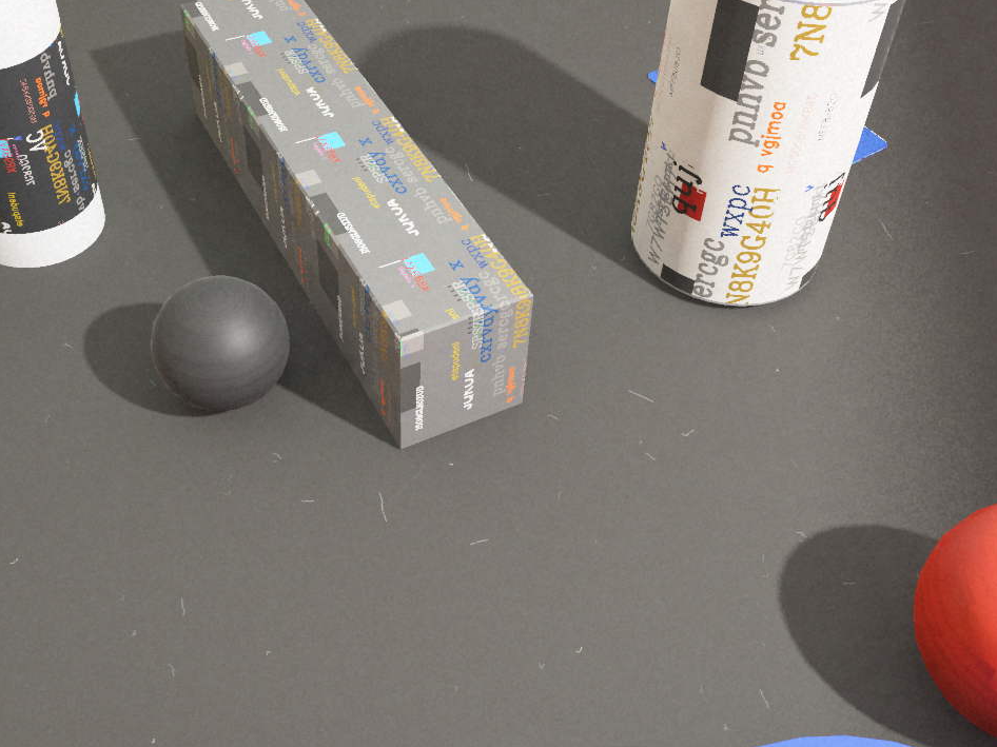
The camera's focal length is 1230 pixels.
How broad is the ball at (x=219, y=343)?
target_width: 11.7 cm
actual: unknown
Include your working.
Distance from the camera ~ 35.3 cm
Edge pixels: (151, 343), (289, 343)
Size in pixels = 289 - 151 = 138 px
Physical size = distance from the camera * size in pixels / focal length = 35.3 * 138 / 1230 = 4.0 cm
